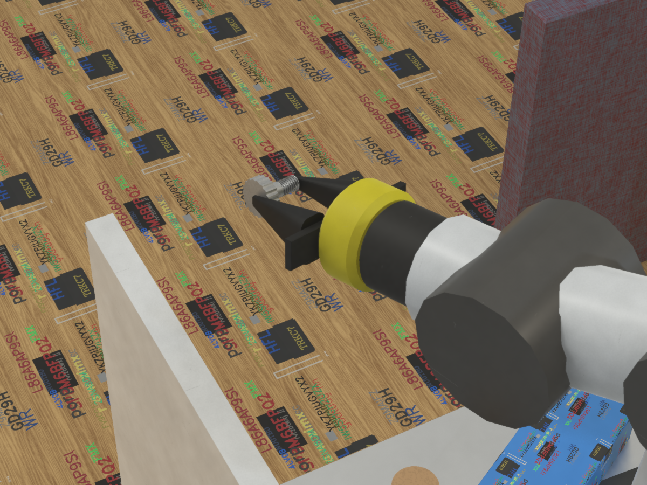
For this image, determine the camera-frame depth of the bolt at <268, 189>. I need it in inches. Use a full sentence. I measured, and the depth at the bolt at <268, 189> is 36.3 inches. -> The z-distance from the camera to the bolt at <268, 189> is 36.3 inches.
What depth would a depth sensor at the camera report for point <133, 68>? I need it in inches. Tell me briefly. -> The range from the camera to point <133, 68> is 111.4 inches.
